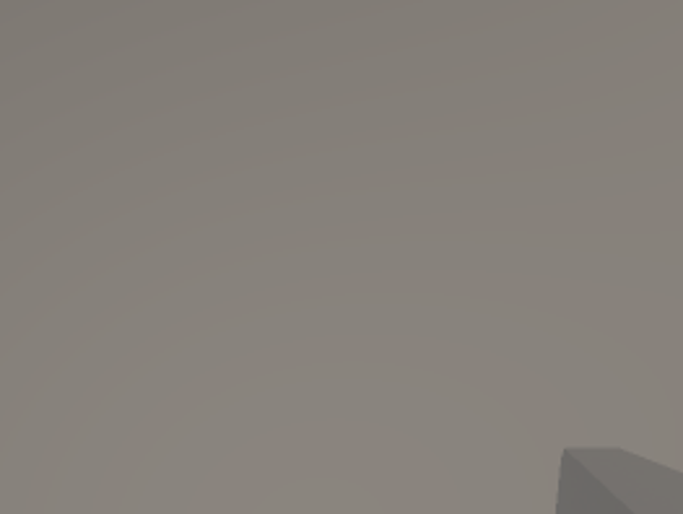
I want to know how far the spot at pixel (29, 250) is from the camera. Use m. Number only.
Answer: 0.25
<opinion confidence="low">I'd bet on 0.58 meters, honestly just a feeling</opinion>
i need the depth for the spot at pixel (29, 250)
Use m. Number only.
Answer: 0.25
